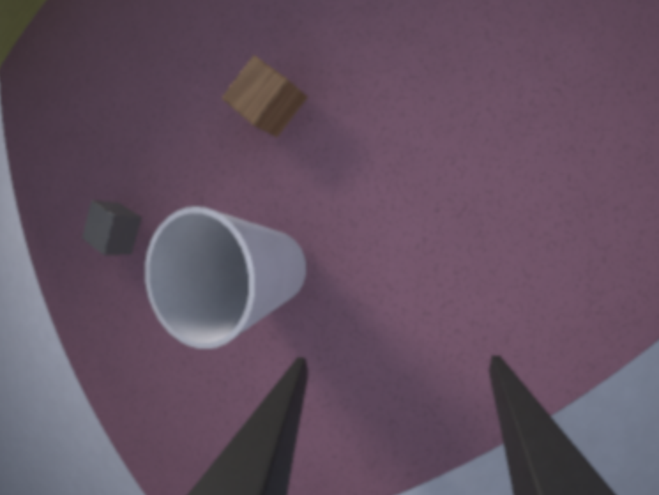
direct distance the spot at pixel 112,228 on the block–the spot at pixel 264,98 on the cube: 17 centimetres.
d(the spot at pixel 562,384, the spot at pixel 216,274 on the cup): 25 centimetres.
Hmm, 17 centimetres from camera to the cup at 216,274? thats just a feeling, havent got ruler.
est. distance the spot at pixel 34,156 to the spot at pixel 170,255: 34 centimetres.
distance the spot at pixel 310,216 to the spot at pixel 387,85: 11 centimetres.
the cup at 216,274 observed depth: 27 centimetres.
